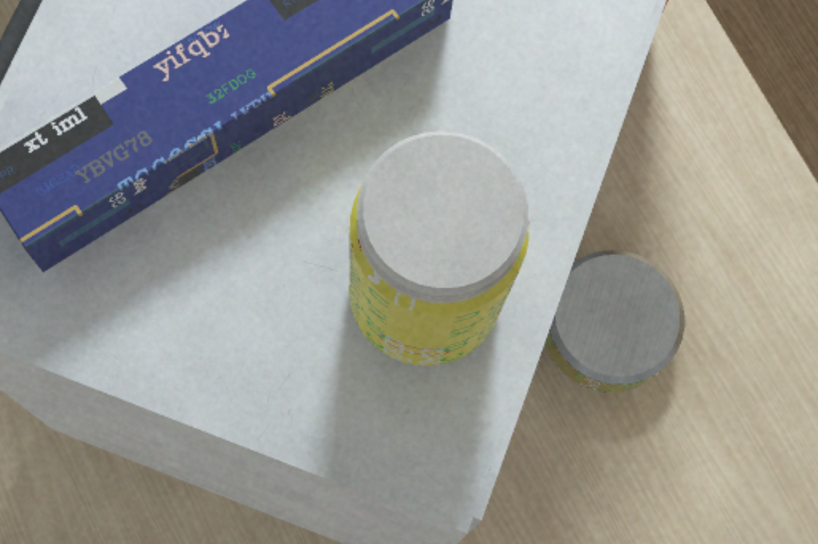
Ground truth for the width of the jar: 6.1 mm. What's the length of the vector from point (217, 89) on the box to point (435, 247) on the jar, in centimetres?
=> About 14.4 centimeters
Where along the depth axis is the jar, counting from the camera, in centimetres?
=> About 46.8 centimeters
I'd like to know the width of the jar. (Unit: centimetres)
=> About 6.1 centimeters, going by the photo. Is 6.1 mm a typo?
